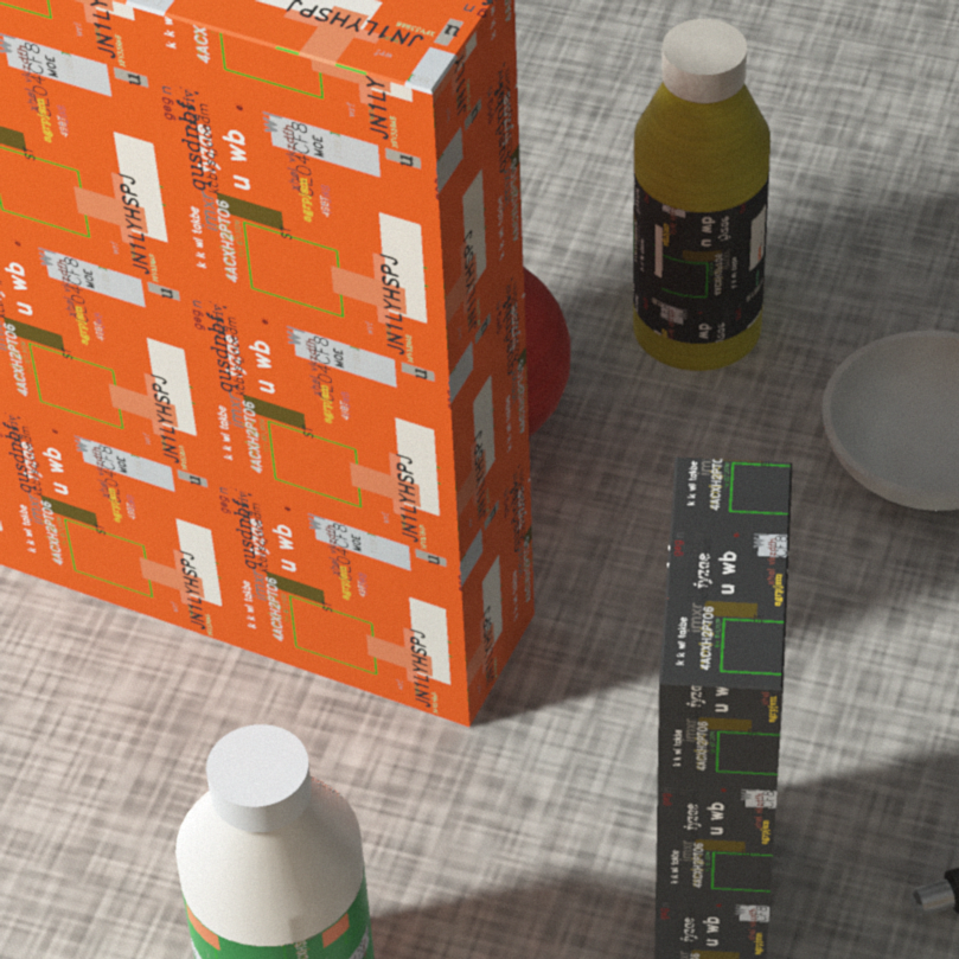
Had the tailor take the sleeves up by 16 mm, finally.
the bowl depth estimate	1212 mm
